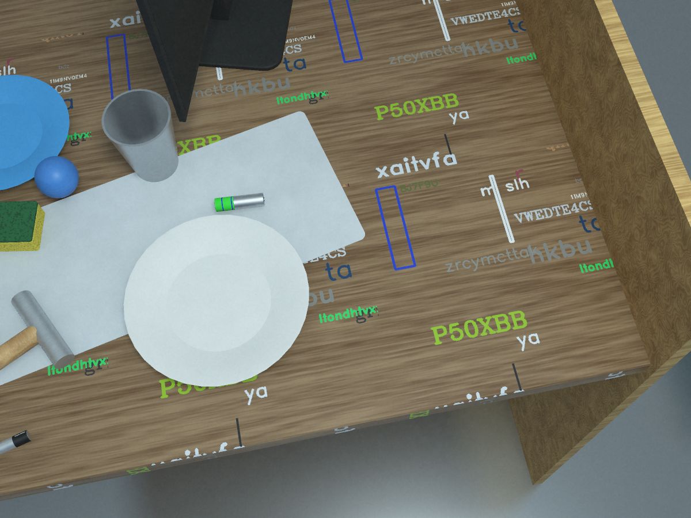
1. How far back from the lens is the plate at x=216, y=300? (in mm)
1043 millimeters
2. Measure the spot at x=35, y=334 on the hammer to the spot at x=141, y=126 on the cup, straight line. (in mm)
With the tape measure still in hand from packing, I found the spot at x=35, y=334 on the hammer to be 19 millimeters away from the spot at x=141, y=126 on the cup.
I think there's been a mix-up: it looks like 311 millimeters, not 19 millimeters.
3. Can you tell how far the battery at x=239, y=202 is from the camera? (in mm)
1088 millimeters
